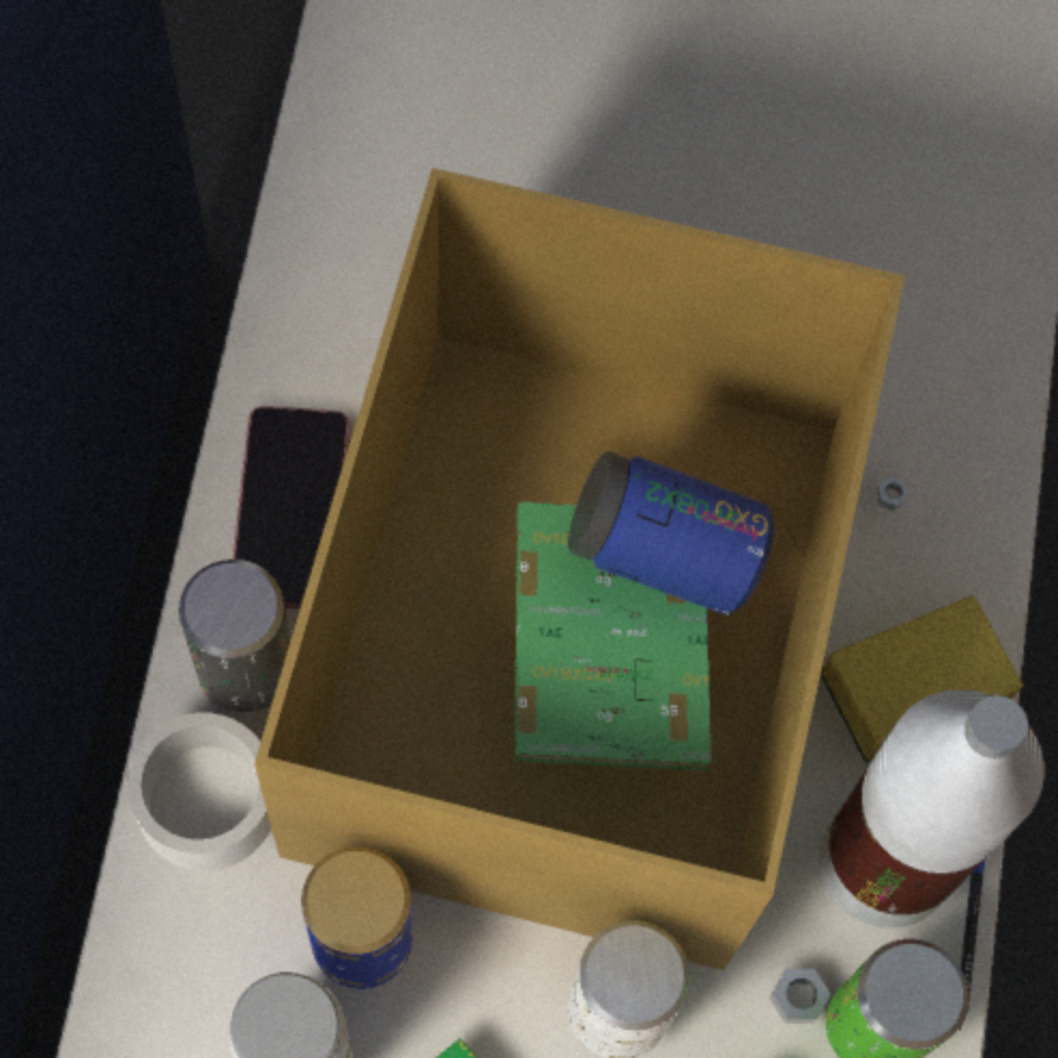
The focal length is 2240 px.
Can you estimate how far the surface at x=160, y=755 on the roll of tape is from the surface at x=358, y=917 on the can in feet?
0.7
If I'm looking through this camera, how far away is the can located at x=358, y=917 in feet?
4.4
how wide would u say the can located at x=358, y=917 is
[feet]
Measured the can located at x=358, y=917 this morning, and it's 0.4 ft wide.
0.4
